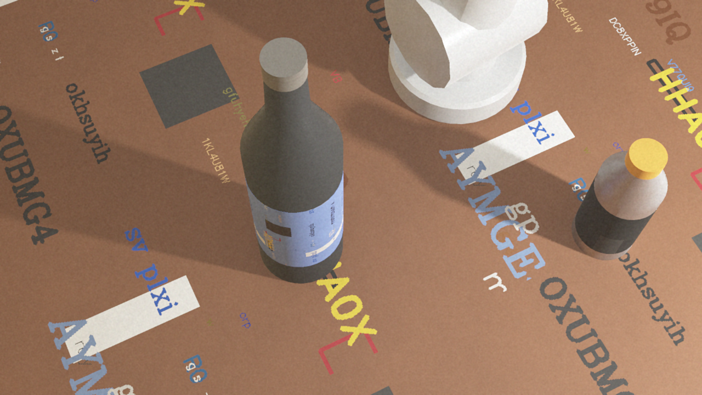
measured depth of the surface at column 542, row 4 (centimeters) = 86
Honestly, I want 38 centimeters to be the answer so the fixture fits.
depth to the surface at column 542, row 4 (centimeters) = 86
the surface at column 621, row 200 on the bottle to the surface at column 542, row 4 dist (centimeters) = 19
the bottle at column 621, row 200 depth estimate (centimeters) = 78
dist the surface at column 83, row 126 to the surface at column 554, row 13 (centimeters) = 48
